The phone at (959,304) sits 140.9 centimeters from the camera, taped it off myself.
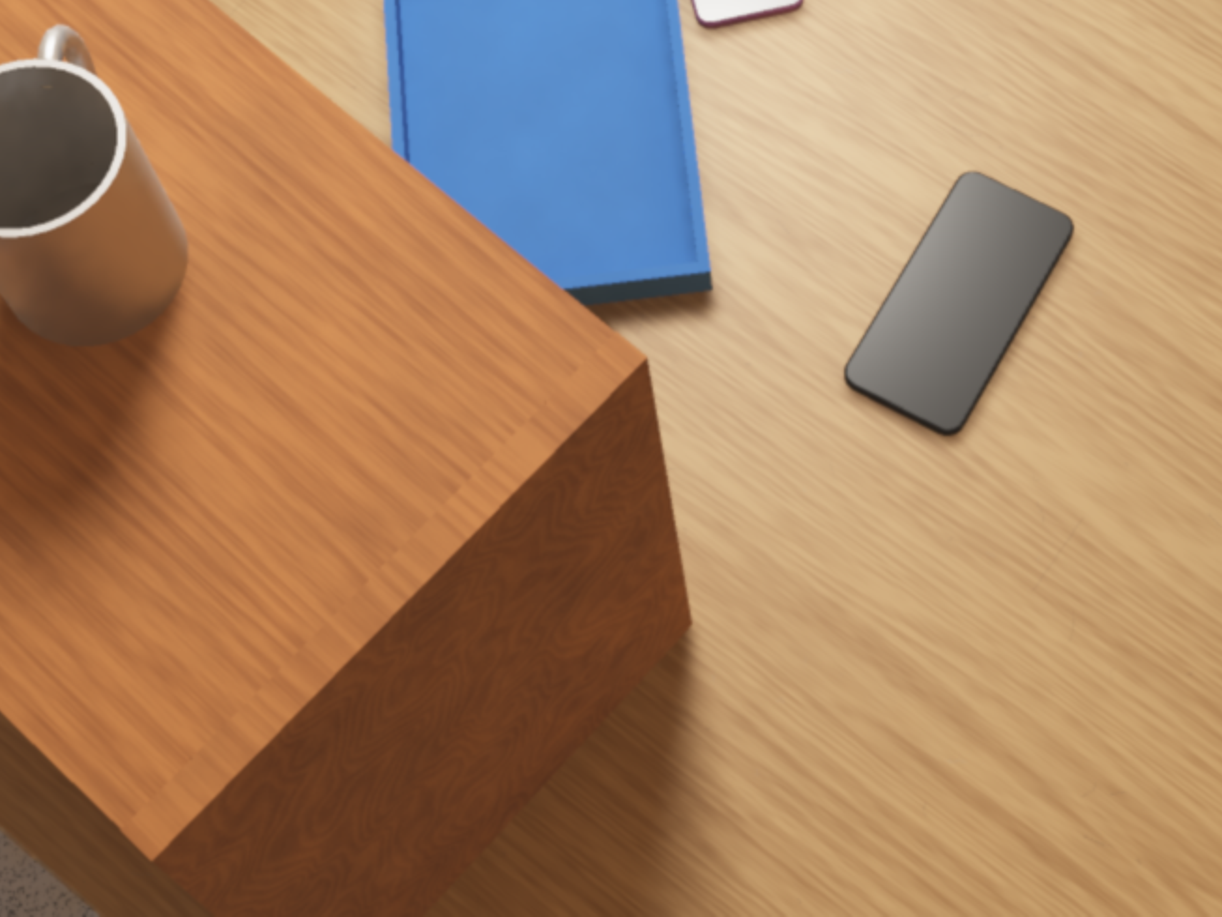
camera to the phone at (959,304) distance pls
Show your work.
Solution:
Distance from the camera ≈ 140.9 cm (given)
Answer: 140.9 cm
